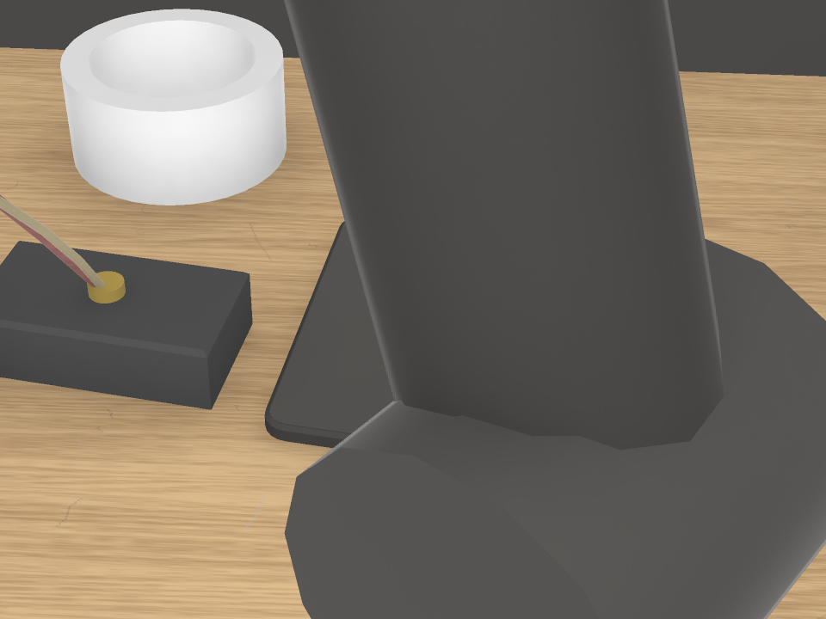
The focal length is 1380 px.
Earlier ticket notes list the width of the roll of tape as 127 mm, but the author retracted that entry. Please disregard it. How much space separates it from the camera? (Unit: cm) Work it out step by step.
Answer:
Real size ≈ 9.8 cm
Edges: (67, 114), (284, 99)
Size in the image = √((284 - 67)² + (114 - 99)²) = 218 px
Distance from the camera = focal length × real size / size in the image = 1380 × 9.8 / 218 = 62.0 cm
